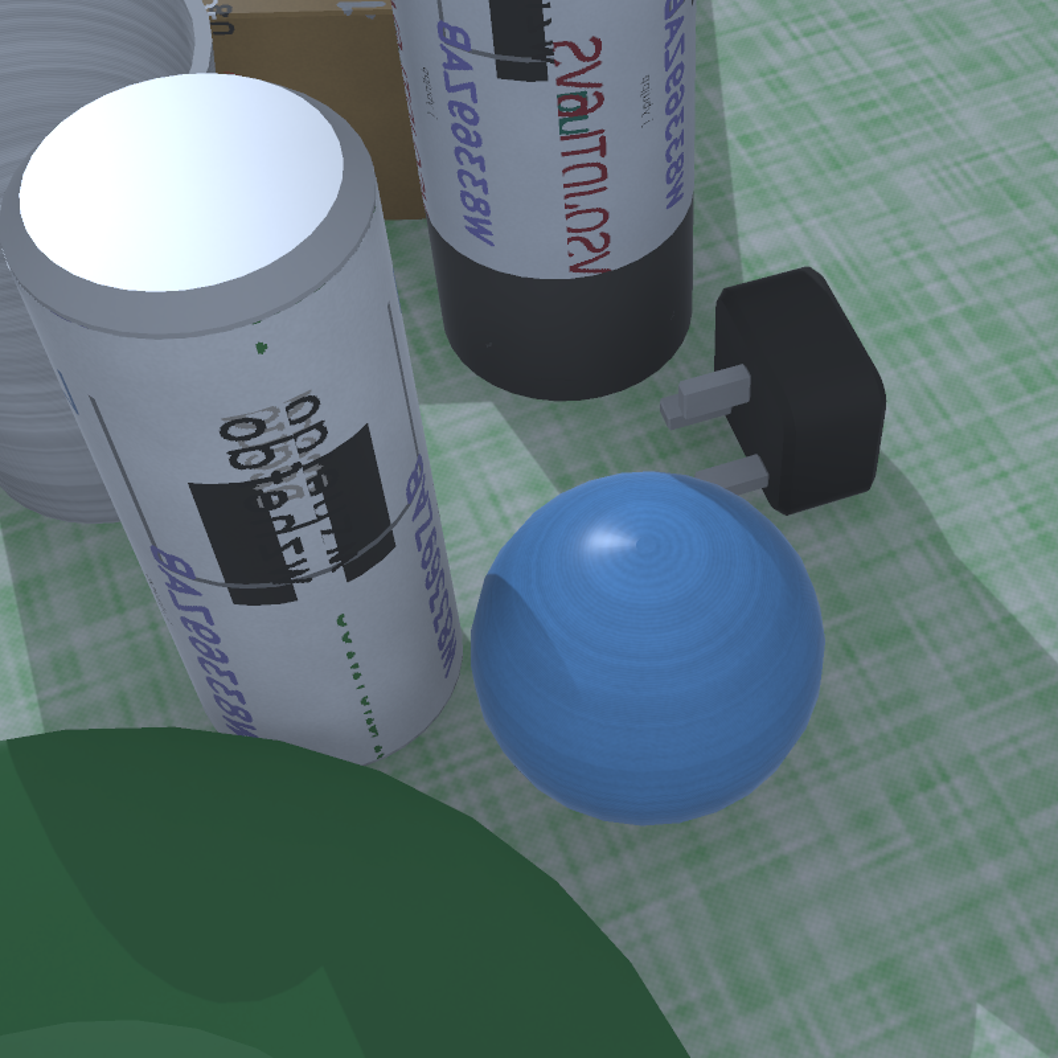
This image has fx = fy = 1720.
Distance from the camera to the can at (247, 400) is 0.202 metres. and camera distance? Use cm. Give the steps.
Distance = 20.2 cm (given)
So the depth is 20.2 cm.
